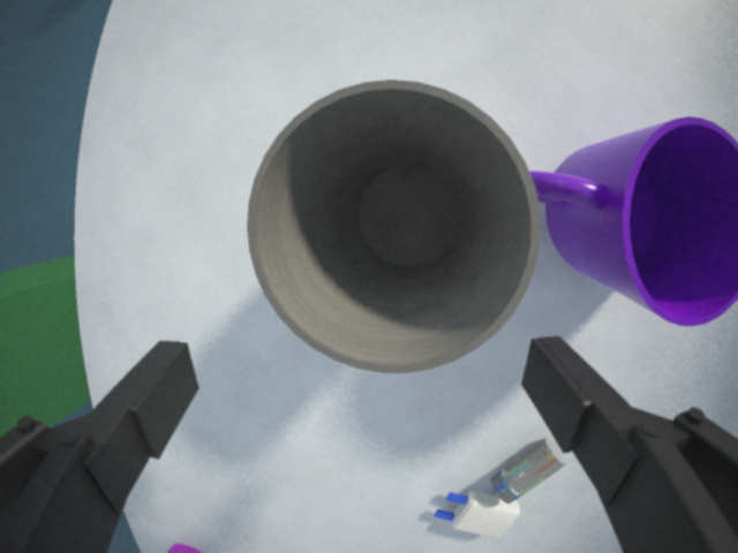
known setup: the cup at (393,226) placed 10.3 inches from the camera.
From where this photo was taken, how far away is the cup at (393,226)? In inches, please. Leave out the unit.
10.3
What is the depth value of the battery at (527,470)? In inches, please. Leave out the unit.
10.2
